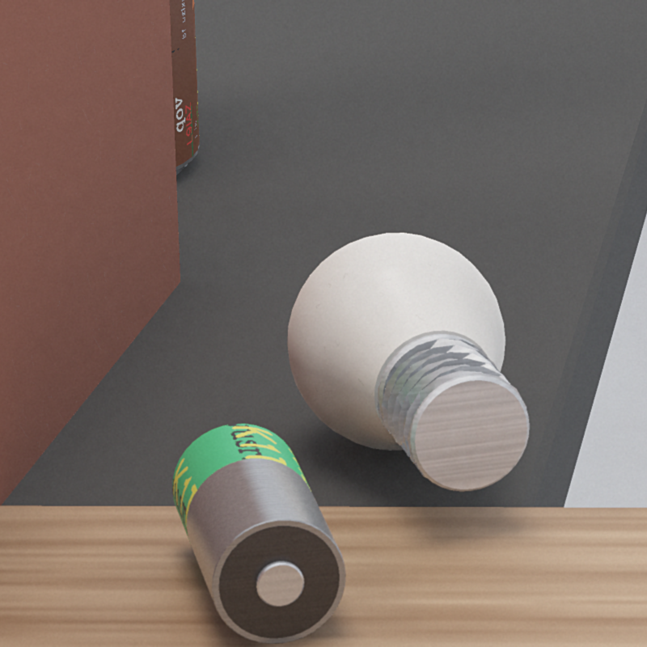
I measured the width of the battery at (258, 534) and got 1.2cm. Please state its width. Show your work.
Actual size ≈ 1.2 cm (your figure)
So the width is 1.2 cm.
